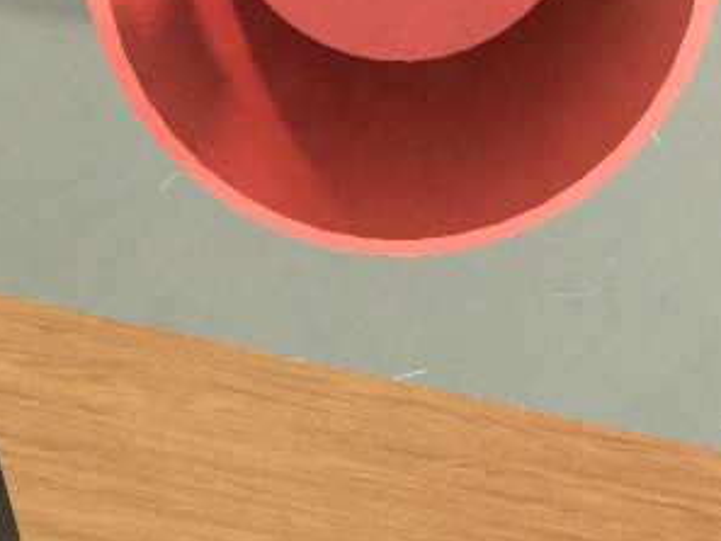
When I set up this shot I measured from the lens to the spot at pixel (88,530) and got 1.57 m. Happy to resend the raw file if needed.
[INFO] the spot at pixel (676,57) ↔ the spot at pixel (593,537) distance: 1.51 m
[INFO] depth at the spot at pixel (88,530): 1.57 m
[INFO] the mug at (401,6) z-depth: 0.21 m
